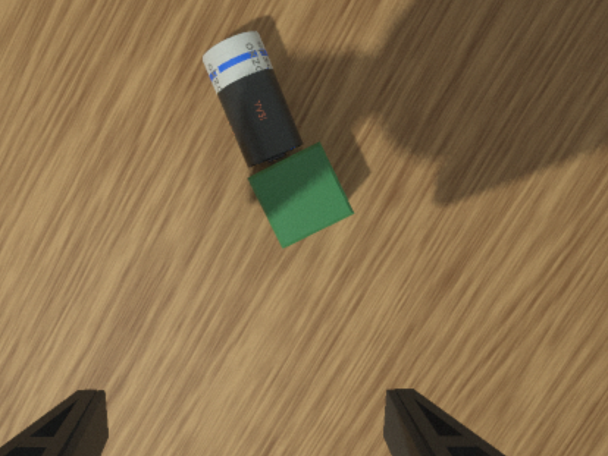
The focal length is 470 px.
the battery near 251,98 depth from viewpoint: 0.187m
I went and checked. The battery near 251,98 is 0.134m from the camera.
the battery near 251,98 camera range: 0.134m
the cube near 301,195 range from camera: 0.134m
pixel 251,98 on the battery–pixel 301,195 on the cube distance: 0.031m
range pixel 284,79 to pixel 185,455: 0.134m
